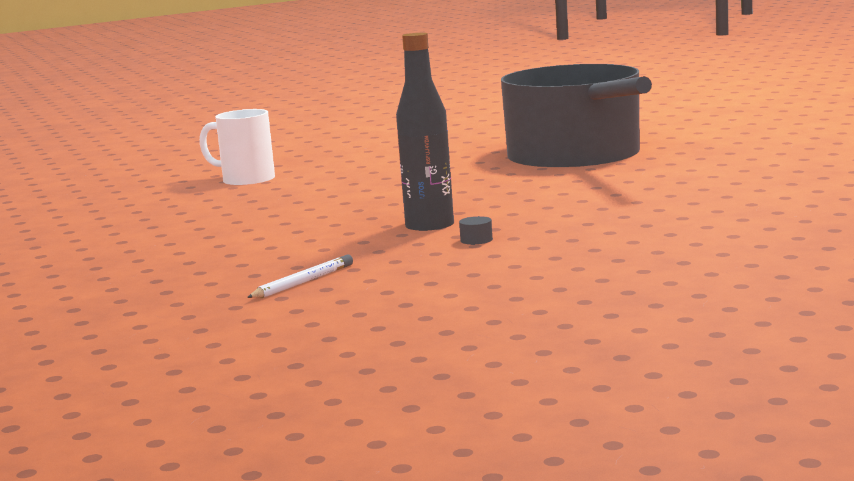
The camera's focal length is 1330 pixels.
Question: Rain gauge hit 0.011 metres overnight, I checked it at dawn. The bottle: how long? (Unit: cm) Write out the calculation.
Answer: Distance ≈ 156.7 cm
Edges: (414, 33), (430, 230)
Size in pixels = √((430 - 414)² + (230 - 33)²) = 198 px
Actual size = distance · size in pixels / focal length = 156.7 · 198 / 1330 = 23.3 cm
